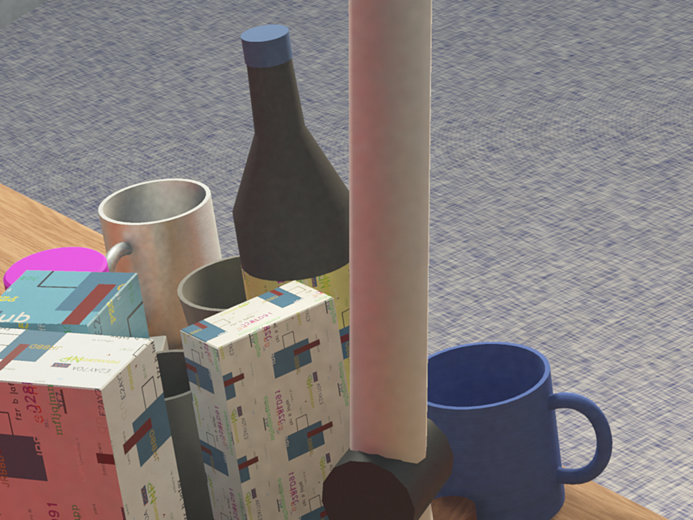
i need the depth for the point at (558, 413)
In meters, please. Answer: About 3.61 m.
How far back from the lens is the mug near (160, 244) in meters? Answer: Approximately 1.92 m.
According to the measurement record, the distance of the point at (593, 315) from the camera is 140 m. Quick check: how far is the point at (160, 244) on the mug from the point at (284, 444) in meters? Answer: ~0.34 m
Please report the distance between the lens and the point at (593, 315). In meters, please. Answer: Roughly 3.88 m. The 140 m figure must have the wrong number or unit.
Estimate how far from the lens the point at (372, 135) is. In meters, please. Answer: It's roughly 1.36 m from the lens.
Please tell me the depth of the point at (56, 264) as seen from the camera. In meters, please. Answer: It's about 1.78 m away.
